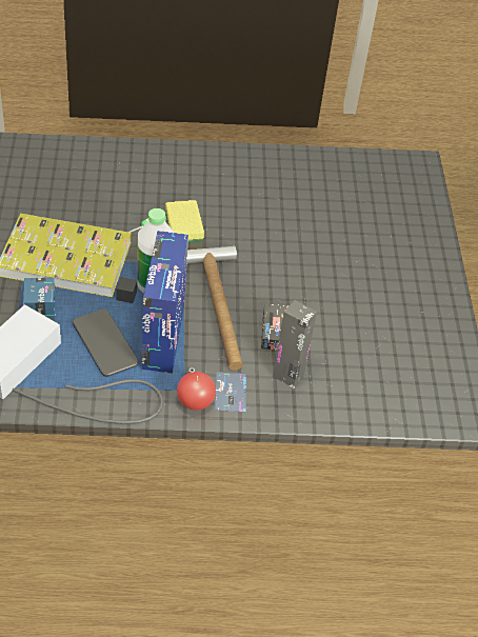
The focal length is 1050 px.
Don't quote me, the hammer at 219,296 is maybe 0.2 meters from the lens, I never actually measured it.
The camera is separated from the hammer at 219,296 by 2 meters.
